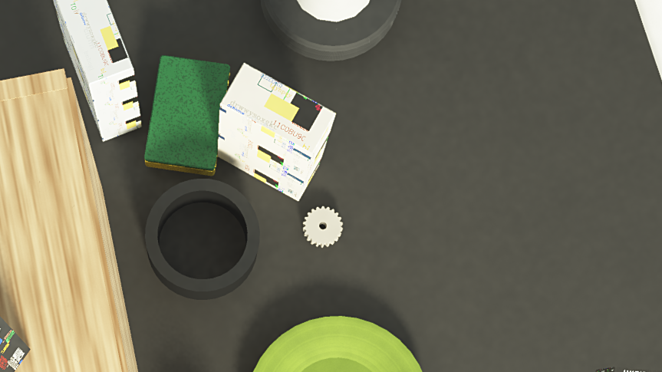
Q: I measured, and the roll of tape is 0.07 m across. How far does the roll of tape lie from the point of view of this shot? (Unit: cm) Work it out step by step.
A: Physical size = 7.0 cm (as stated)
Edges: (145, 239), (259, 239)
Size in the image = 259 - 145 = 114 px
Focal length ≈ 1580 px
Distance = focal length · physical size / size in the image = 1580 · 7.0 / 114 = 97.0 cm
